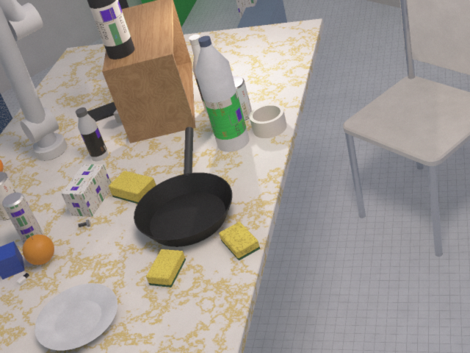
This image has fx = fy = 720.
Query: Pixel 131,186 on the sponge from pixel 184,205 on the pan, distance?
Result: I get 0.5 feet.
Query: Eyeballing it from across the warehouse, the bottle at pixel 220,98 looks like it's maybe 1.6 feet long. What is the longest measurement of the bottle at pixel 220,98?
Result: Roughly 1 foot.
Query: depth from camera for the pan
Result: 5.7 feet.
